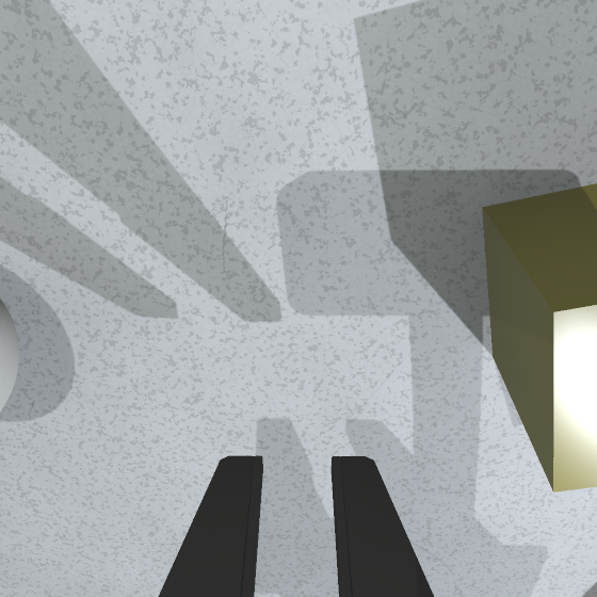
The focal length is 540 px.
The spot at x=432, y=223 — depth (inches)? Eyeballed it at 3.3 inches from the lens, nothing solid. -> Roughly 4.6 inches from the viewpoint.
